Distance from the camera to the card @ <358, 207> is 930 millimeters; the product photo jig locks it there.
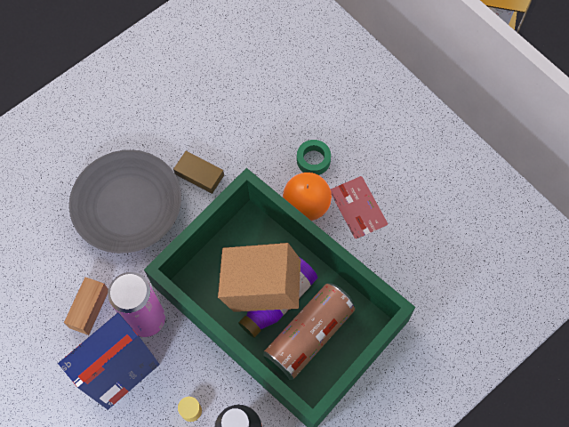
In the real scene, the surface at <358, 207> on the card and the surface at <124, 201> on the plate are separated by 264 millimeters, point to point.
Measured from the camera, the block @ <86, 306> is 865 millimeters away.
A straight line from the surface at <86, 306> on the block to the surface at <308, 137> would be 317 millimeters long.
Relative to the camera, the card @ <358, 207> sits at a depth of 930 millimeters.
